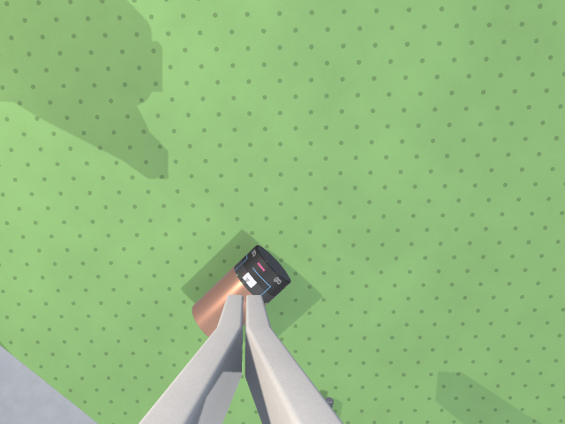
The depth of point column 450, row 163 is 10.4 inches.
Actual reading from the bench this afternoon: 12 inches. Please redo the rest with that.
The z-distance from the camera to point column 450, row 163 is 12 inches.
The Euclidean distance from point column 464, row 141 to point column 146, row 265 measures 10.5 inches.
